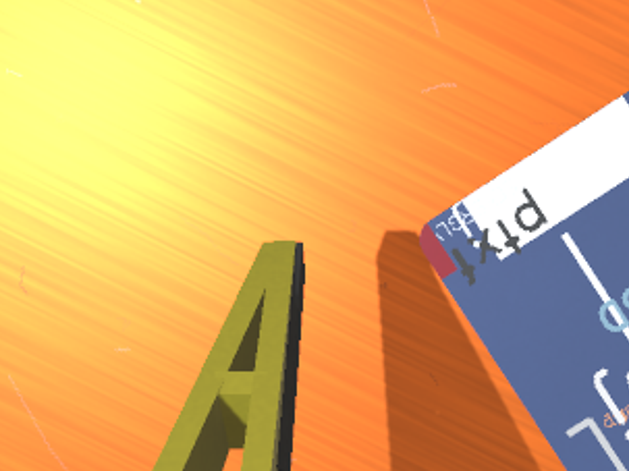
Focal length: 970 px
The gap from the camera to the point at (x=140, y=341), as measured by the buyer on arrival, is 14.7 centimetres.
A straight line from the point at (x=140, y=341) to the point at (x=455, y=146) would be 5.5 centimetres long.
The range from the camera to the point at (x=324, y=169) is 14.2 centimetres.
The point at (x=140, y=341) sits 14.7 centimetres from the camera.
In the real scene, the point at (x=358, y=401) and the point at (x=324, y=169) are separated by 3.5 centimetres, point to point.
